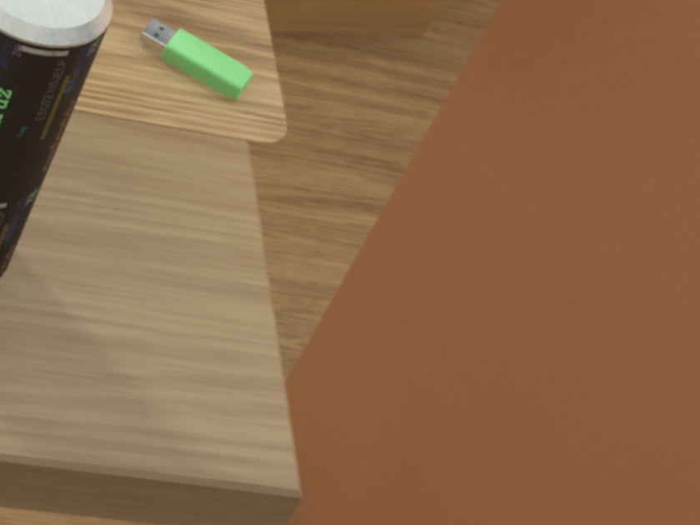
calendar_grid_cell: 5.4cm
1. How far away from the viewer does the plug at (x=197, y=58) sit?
96.1cm
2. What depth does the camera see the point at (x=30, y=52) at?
74.6cm
